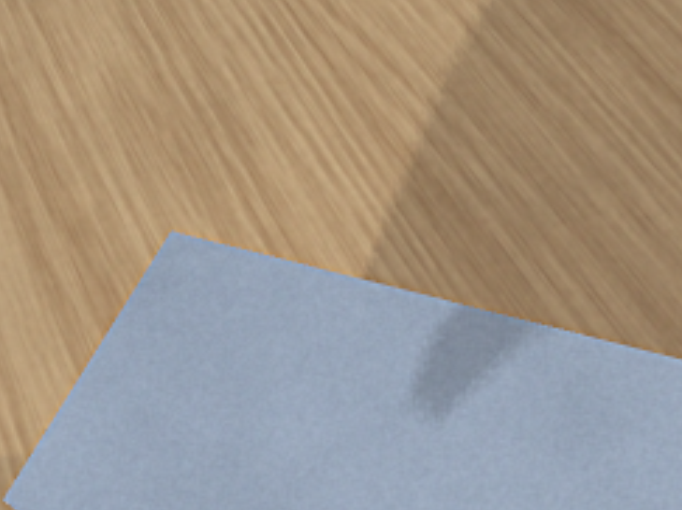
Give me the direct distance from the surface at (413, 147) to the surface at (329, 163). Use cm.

~2.5 cm

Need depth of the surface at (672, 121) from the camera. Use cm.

~33.6 cm

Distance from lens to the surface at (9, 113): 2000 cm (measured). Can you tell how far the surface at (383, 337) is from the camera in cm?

~21.4 cm

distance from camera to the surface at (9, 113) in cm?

It looks closer to 41.6 cm, so I'd double-check that 2000 cm.

